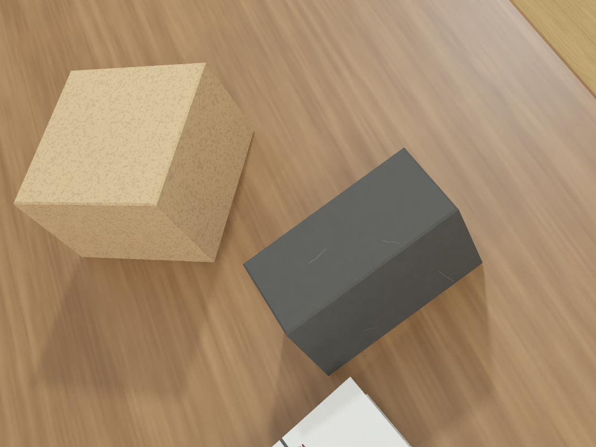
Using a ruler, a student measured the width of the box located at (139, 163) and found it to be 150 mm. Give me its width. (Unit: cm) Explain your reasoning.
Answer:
True size ≈ 15.0 cm (your figure)
There's nothing to calculate: the width is 15.0 cm.
